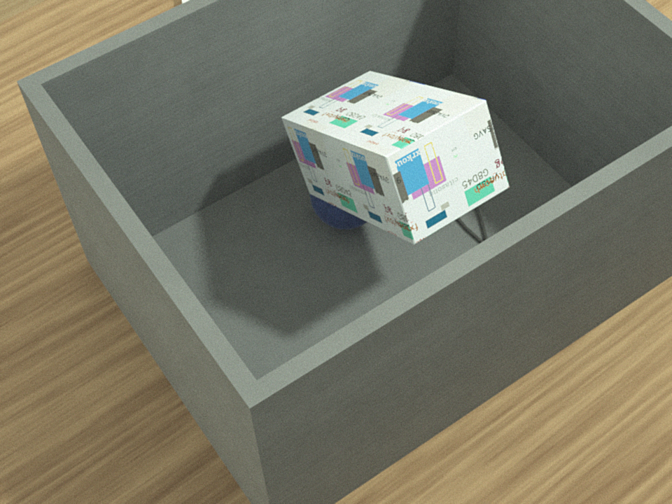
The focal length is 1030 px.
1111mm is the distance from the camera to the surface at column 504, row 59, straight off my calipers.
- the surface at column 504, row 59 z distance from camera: 1111mm.
